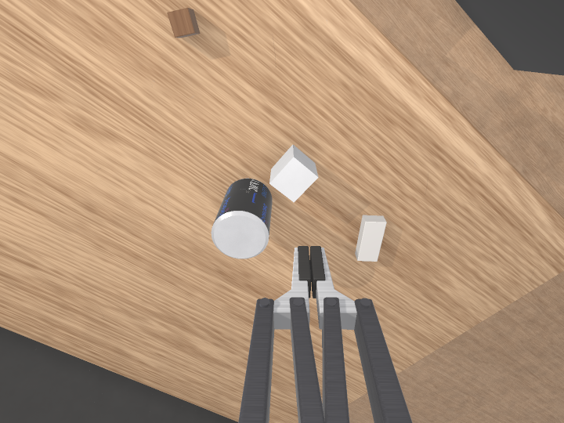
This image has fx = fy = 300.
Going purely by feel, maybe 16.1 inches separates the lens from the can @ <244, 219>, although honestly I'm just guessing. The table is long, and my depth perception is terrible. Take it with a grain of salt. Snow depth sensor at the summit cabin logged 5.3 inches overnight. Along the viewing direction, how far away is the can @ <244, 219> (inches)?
about 14.4 inches
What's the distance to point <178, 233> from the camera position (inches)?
about 20.1 inches
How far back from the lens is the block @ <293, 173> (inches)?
about 15.5 inches
